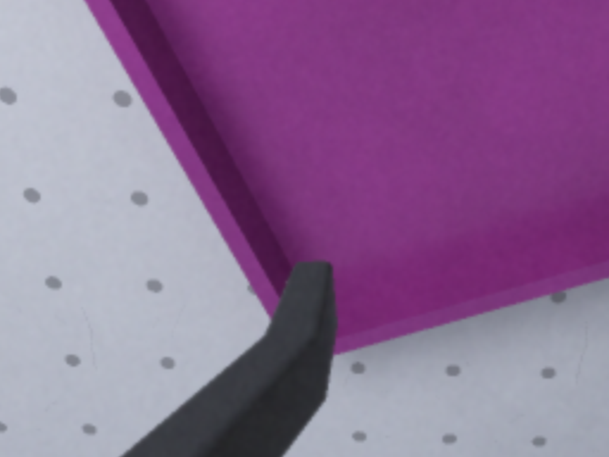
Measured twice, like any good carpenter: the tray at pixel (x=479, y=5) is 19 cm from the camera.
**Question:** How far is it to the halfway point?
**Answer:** That comes to 9.5 cm.

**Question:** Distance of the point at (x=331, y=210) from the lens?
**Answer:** Depth: 22.8 cm.

